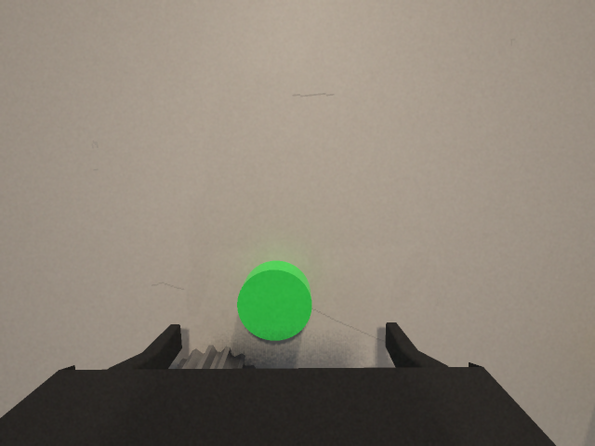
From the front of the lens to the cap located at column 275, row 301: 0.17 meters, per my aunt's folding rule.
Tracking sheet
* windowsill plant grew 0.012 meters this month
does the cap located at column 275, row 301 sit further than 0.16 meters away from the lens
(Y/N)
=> Y.
